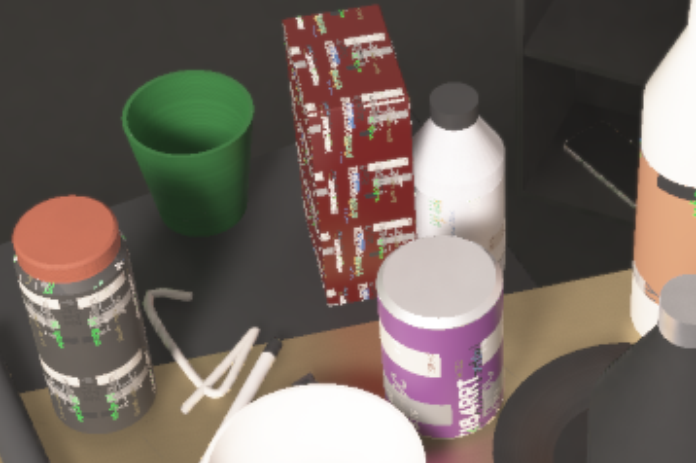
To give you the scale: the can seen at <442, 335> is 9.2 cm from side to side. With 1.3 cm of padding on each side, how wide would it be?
11.8 cm

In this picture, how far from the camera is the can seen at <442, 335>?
around 144.8 cm

